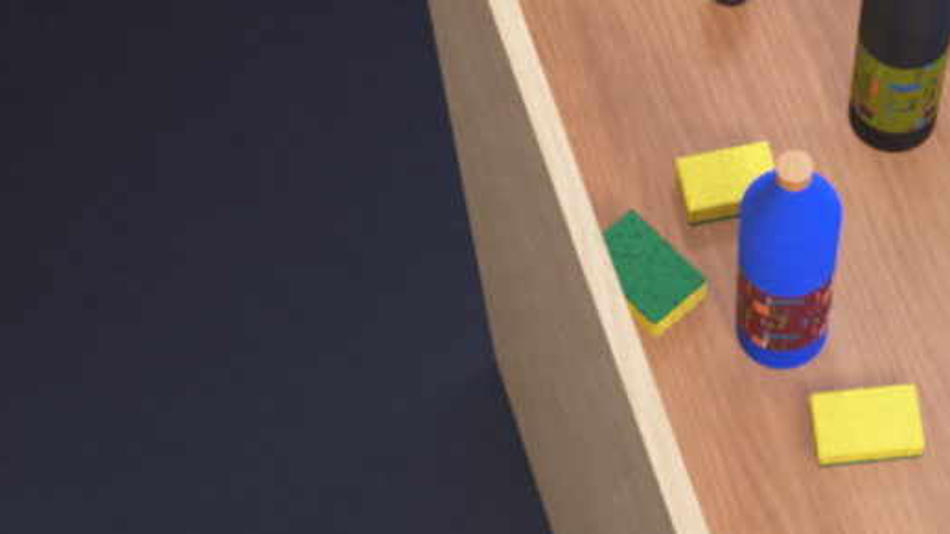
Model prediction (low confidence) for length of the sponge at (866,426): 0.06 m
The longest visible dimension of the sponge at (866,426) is 0.1 m.
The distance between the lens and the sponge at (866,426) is 2.06 m.
